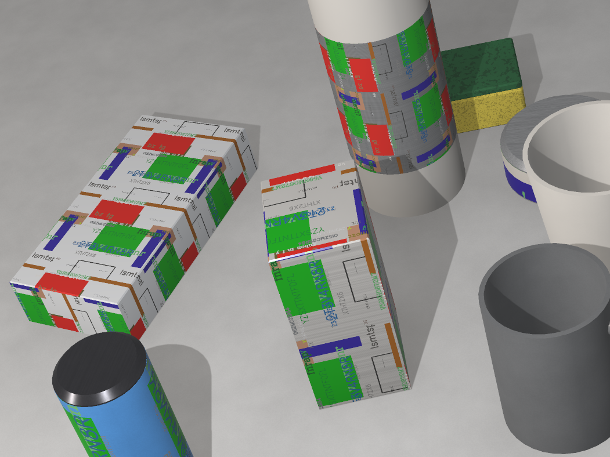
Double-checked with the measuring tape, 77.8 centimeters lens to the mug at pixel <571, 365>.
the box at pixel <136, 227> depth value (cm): 100.1
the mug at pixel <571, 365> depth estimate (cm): 77.8
